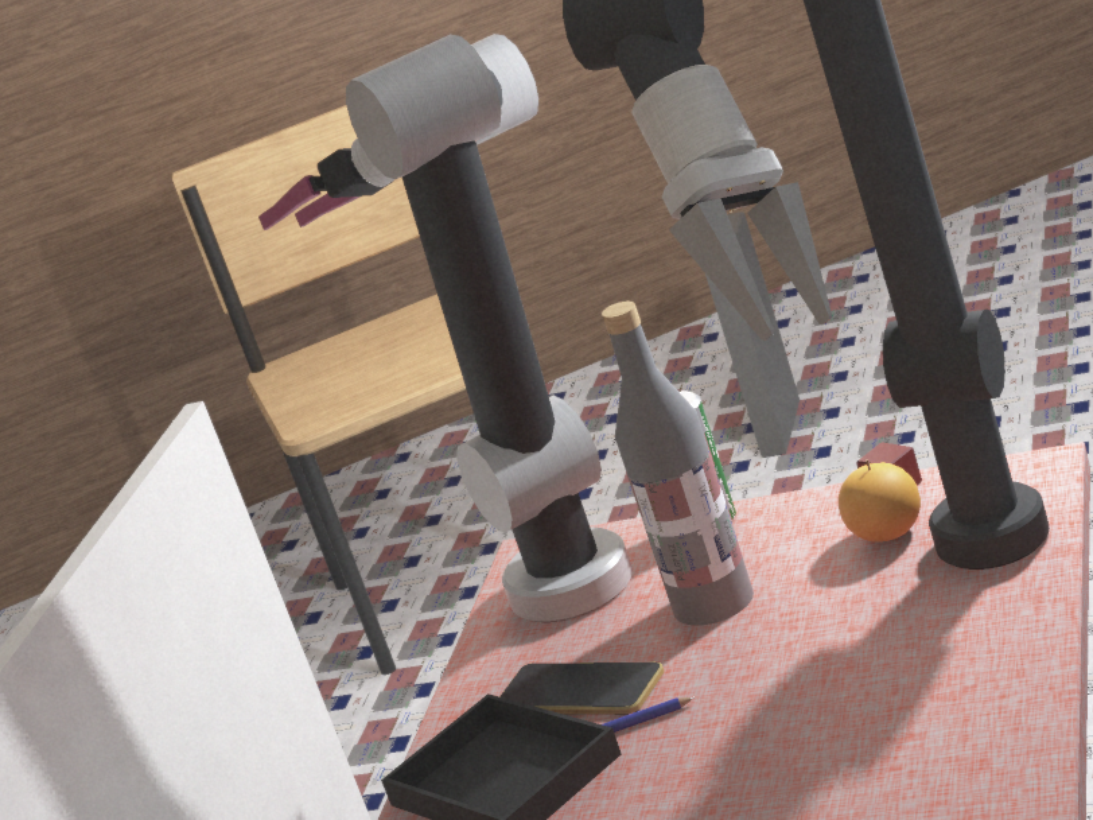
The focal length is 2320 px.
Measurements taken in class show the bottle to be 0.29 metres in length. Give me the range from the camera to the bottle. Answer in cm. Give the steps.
Actual size = 29.0 cm (given)
Opposite edges: (617, 303), (718, 621)
Apparent size = sqrt((718 - 617)**2 + (621 - 303)**2) = 334 px
Depth = focal length * actual size / apparent size = 2320 * 29.0 / 334 = 201.4 cm
